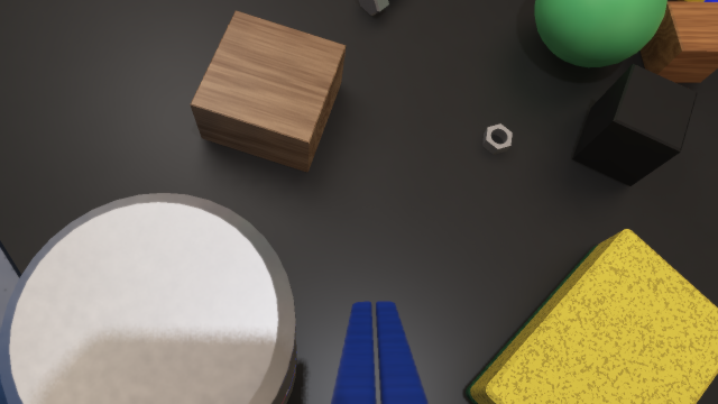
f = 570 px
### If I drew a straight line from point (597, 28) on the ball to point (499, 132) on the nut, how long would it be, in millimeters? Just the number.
66

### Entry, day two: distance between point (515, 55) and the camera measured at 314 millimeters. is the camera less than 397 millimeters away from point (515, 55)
yes

